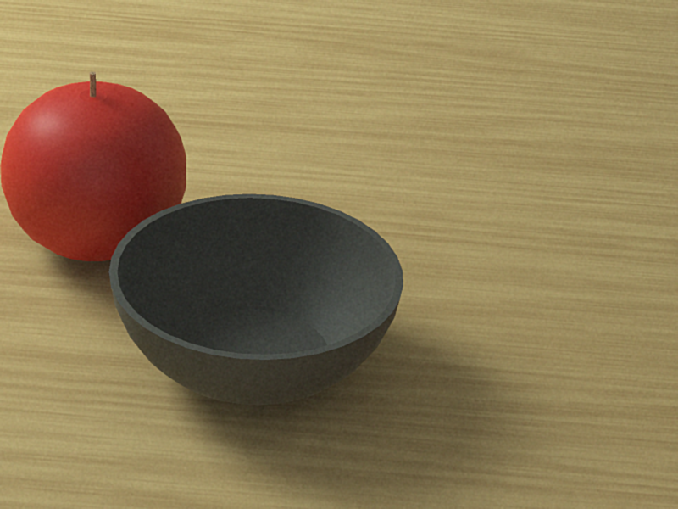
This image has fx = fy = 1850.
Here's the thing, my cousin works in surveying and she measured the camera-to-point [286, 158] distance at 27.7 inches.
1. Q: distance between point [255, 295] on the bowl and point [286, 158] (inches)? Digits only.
4
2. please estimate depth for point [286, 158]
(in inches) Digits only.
27.7
